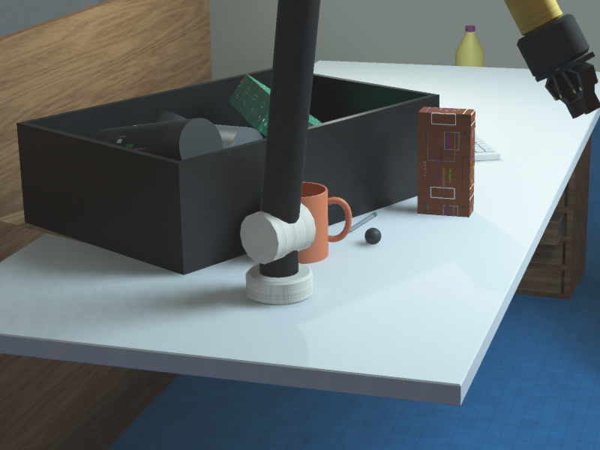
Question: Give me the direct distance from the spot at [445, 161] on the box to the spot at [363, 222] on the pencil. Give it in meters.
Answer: 0.17

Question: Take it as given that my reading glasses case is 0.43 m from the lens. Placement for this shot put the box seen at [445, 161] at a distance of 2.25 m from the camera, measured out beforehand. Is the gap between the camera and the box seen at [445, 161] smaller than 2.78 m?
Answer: Yes.

